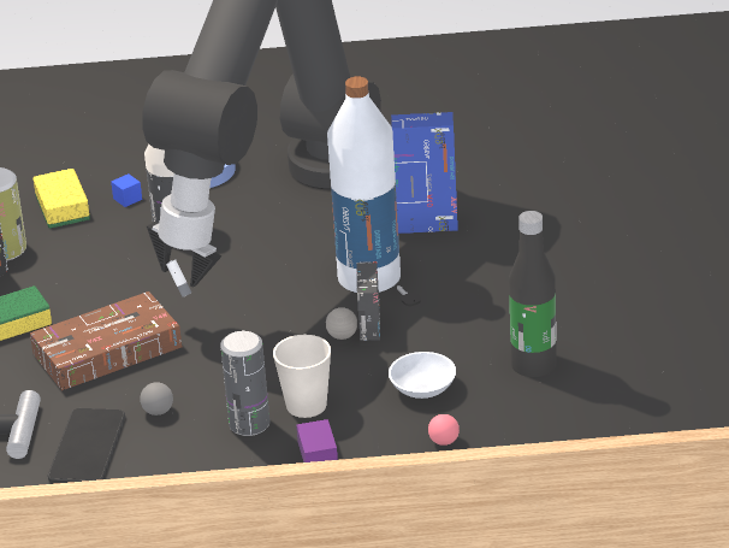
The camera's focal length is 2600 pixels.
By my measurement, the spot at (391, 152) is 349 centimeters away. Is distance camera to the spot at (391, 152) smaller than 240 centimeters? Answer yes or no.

No.

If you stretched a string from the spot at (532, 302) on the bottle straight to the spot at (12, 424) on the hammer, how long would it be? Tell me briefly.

Straight line: 69 centimeters.

